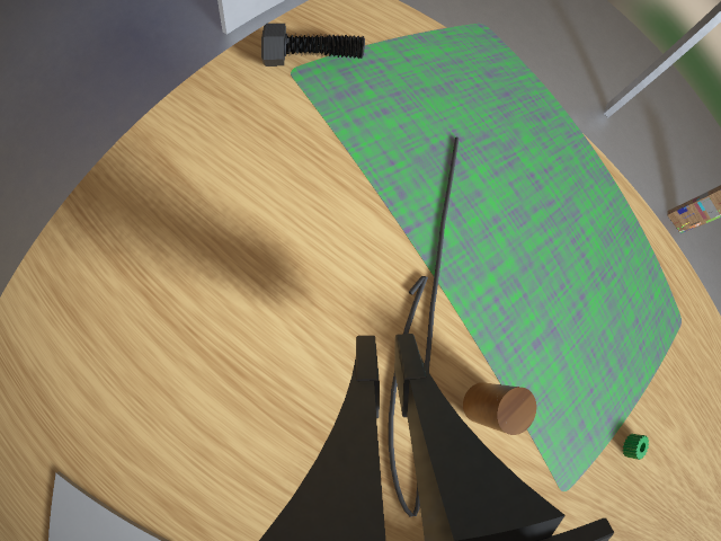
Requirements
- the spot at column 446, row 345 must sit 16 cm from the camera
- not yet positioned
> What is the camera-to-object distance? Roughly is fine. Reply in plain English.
The camera is 20 cm from the spot at column 446, row 345.
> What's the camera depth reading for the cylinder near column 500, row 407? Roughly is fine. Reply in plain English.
It's about 16 cm away.
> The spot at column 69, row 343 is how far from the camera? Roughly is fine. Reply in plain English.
That's 16 cm.
